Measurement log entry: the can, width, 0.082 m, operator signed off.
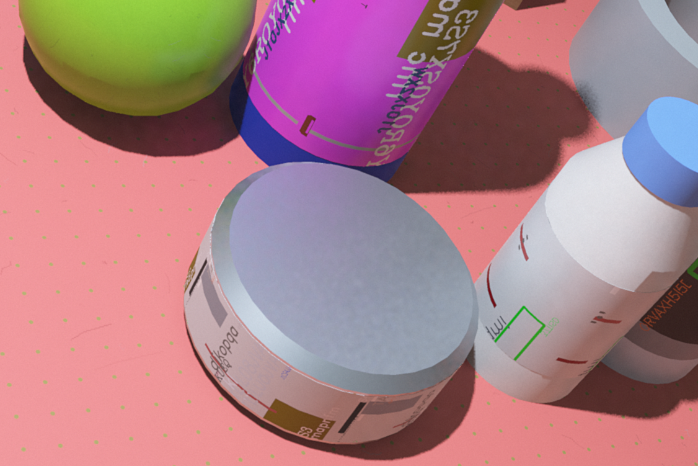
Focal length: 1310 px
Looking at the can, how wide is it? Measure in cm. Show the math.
True span = 8.2 cm (given)
So the width is 8.2 cm.
